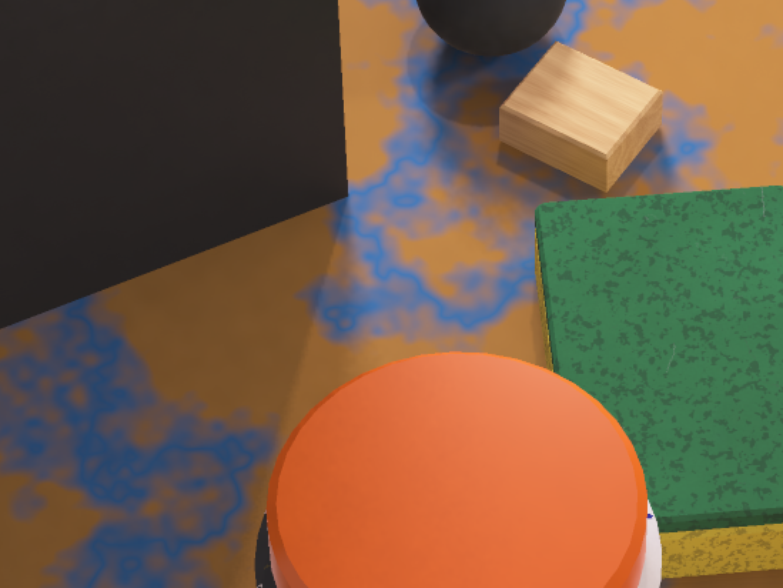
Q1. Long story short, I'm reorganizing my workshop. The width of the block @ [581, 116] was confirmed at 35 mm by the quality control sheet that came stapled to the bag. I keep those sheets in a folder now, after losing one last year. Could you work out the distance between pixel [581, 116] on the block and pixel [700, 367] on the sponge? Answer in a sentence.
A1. It comes to 92 mm.

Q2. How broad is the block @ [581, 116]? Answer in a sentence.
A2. I'll go with the given 35 mm.

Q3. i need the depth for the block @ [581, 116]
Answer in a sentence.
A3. It's 1016 mm away.

